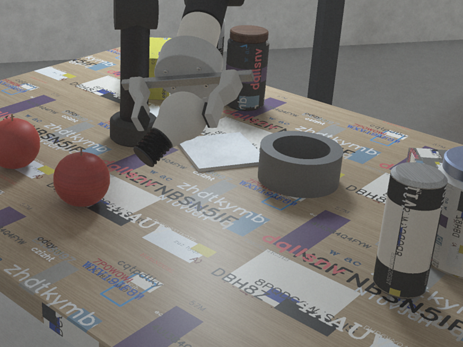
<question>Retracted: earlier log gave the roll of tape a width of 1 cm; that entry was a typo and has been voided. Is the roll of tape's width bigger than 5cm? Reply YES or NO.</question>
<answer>YES</answer>
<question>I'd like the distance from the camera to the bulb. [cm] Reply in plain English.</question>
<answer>Depth: 65.3cm.</answer>
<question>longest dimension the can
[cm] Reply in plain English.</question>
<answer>14cm, roughly.</answer>
